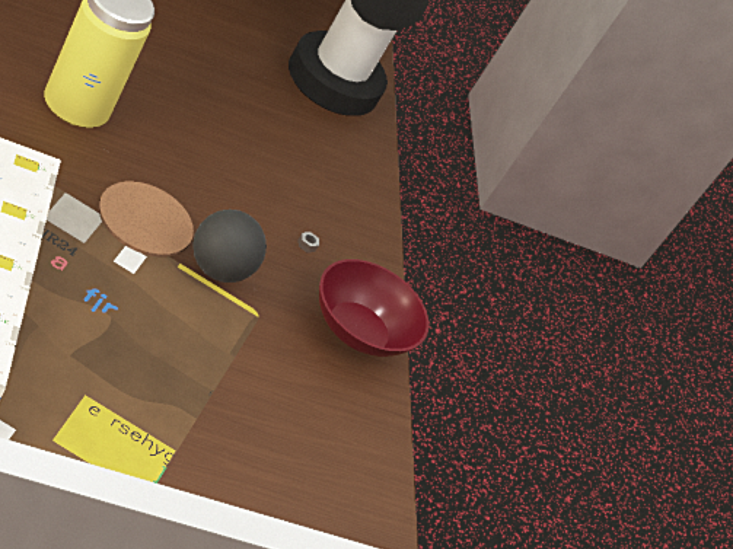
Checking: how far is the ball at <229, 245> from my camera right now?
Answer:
1.53 metres
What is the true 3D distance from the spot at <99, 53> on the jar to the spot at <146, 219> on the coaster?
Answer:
0.17 metres
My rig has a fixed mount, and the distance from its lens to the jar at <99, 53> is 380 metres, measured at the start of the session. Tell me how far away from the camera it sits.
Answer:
I think there's been a mix-up: it looks like 1.58 metres, not 380 metres.
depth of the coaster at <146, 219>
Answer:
1.59 metres
